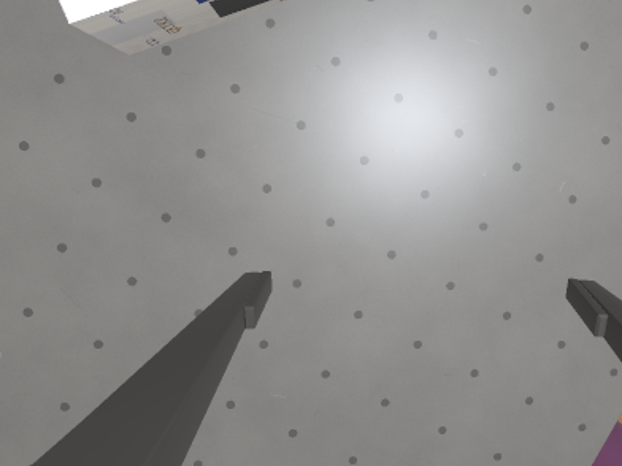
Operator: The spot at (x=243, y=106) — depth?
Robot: 202 mm
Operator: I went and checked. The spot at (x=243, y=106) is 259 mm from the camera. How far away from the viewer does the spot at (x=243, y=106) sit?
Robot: 259 mm
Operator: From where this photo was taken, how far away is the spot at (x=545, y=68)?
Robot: 249 mm
